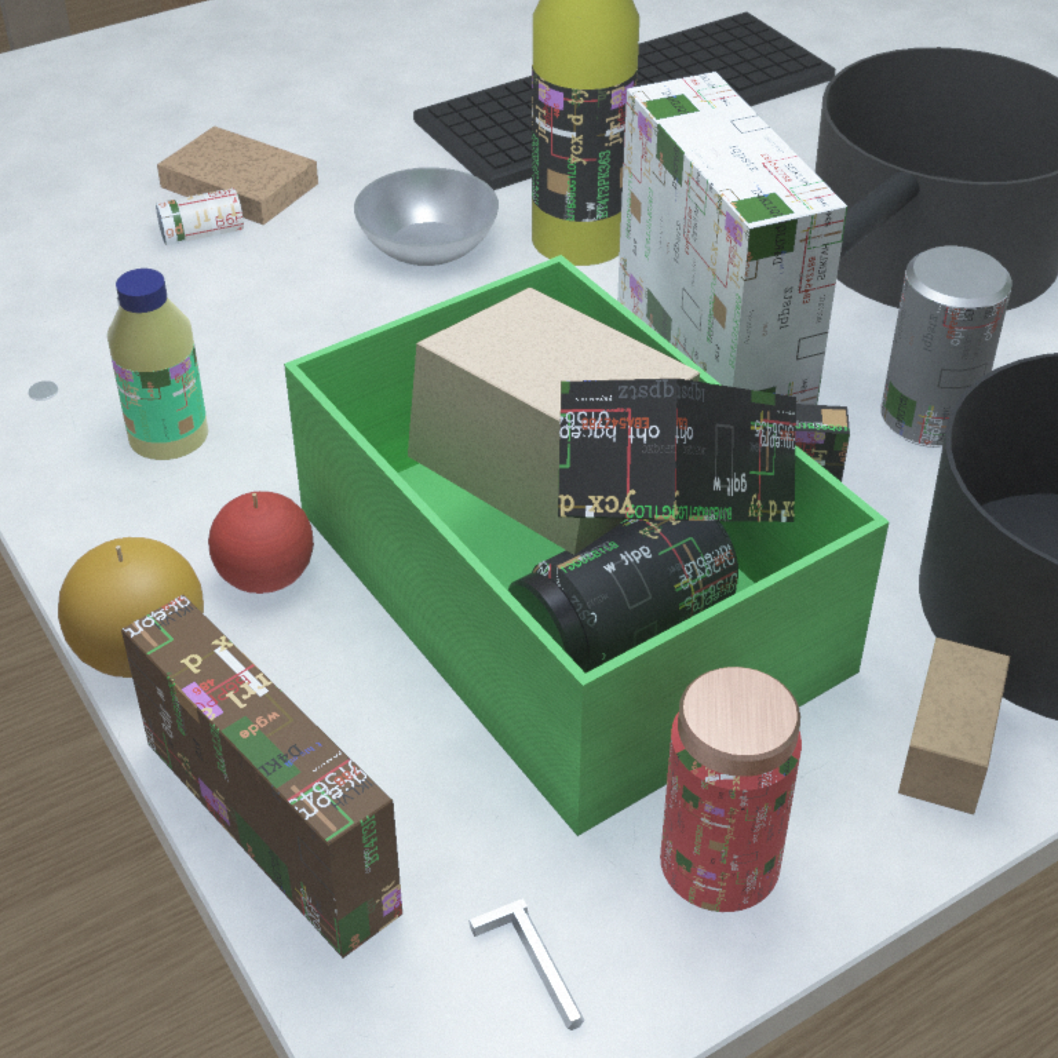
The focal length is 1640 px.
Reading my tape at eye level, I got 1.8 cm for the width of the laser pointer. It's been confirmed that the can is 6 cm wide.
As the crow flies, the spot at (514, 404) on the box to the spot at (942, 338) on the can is 28 cm.
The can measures 6 cm across.
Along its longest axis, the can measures 12 cm.
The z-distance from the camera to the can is 97 cm.
